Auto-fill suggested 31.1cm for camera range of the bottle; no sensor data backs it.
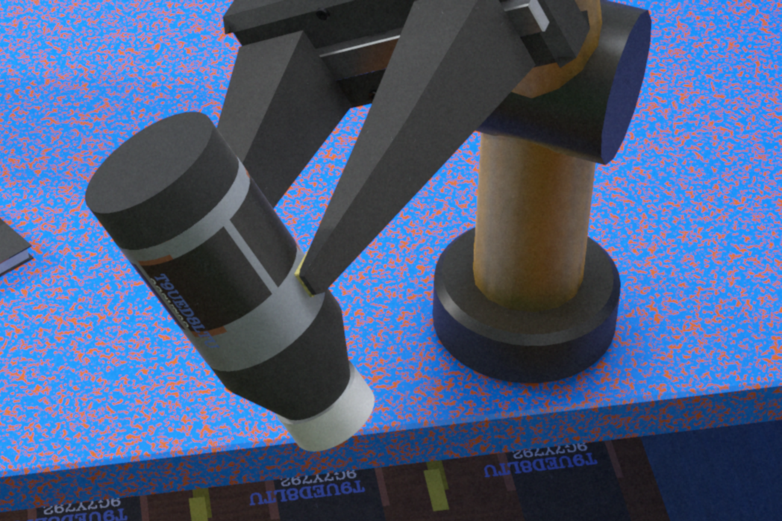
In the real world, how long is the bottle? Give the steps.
Depth ≈ 60.0 cm
Endpoints: (130, 137), (353, 435)
Span in the image = sqrt((353 - 130)^2 + (435 - 137)^2) = 372 px
Focal length ≈ 1920 px
Physical span = depth * span in the image / focal length = 60.0 * 372 / 1920 = 11.6 cm
